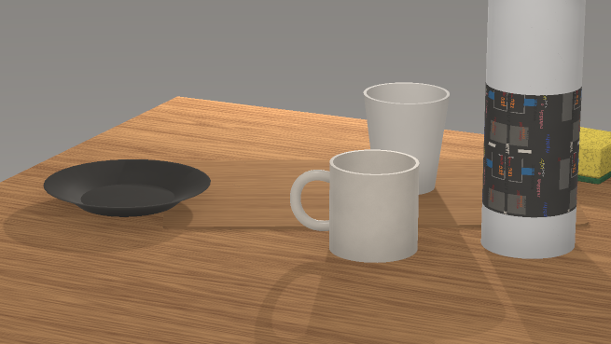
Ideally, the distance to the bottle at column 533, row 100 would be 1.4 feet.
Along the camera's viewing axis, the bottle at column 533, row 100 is 5.9 feet out.
